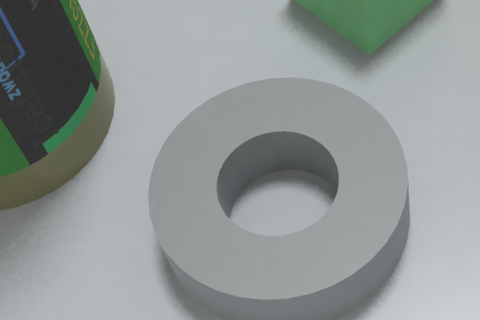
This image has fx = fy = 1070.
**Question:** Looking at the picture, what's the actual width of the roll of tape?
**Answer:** 2.6 inches

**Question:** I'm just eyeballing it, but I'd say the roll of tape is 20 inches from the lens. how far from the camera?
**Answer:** 11.4 inches

